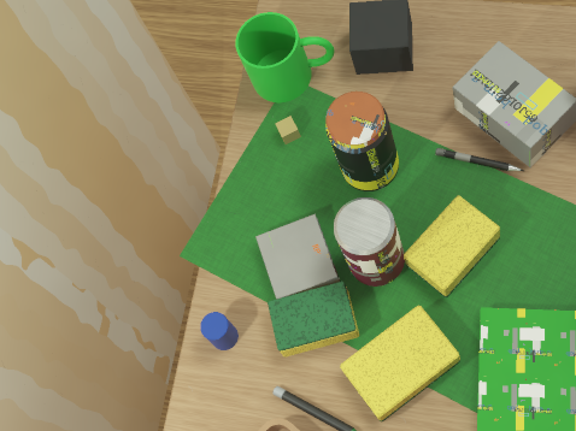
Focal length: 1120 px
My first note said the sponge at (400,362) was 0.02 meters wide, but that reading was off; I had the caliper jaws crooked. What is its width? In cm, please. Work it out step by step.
Depth ≈ 122.5 cm
Edges: (379, 334), (422, 391)
Apparent span = √((422 − 379)² + (391 − 334)²) = 71 px
Physical span = depth × apparent span ÷ focal length = 122.5 × 71 ÷ 1120 = 7.8 cm
